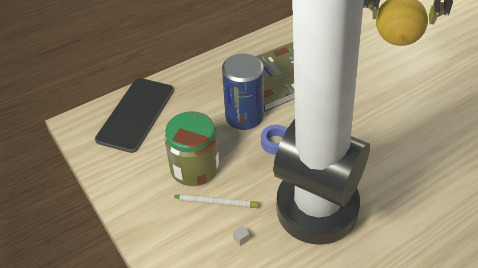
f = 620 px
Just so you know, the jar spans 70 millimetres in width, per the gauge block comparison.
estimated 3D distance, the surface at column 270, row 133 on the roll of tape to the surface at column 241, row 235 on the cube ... 190 millimetres
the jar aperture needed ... 70 millimetres
